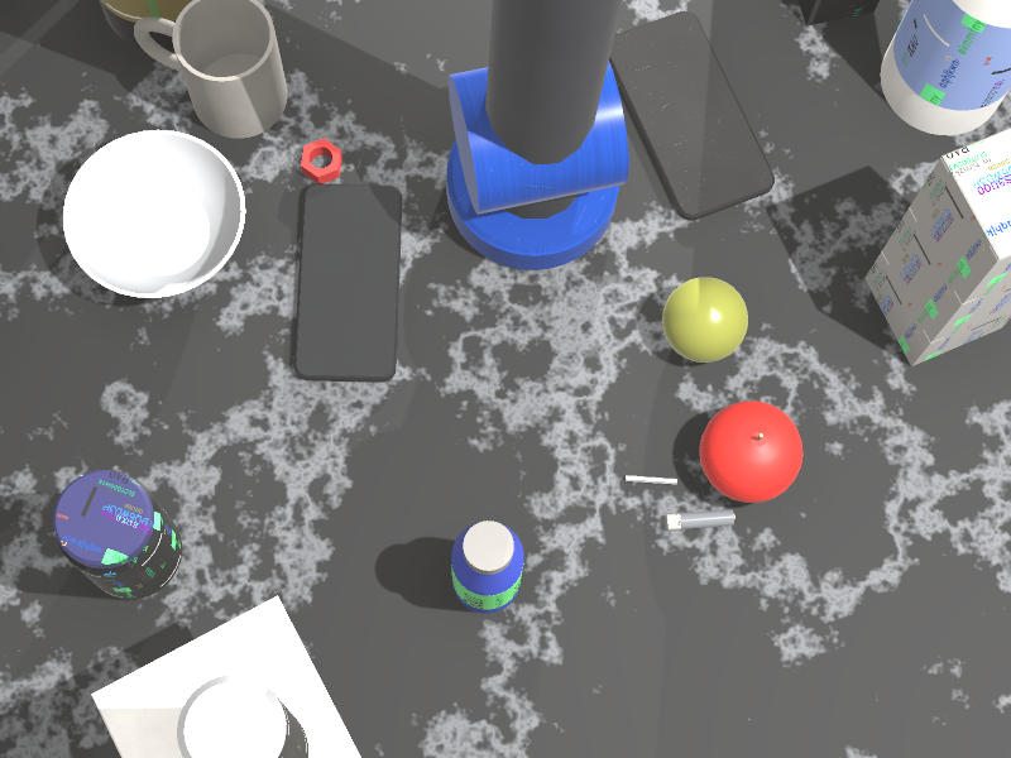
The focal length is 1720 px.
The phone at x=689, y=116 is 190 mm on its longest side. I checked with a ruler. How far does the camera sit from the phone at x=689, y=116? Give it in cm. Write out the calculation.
Real size = 19.0 cm, as given
Opposite edges: (646, 24), (731, 205)
Size in the image = sqrt((731 - 646)^2 + (205 - 24)^2) = 200 px
Distance from the camera = focal length * real size / size in the image = 1720 * 19.0 / 200 = 163.4 cm
